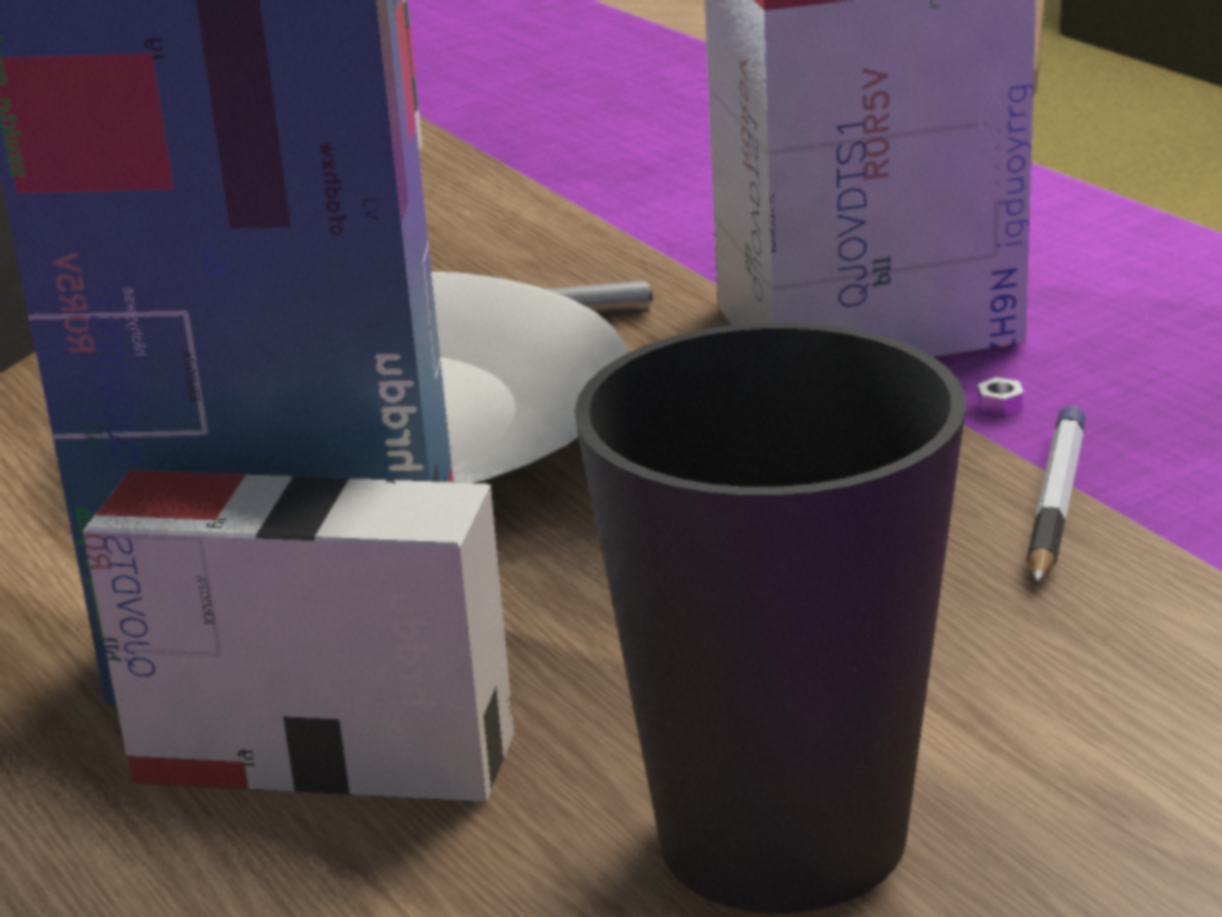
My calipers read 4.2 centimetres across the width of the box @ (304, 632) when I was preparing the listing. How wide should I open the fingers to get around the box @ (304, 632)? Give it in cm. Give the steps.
True size ≈ 4.2 cm (given)
There's nothing to calculate: the width is 4.2 cm.
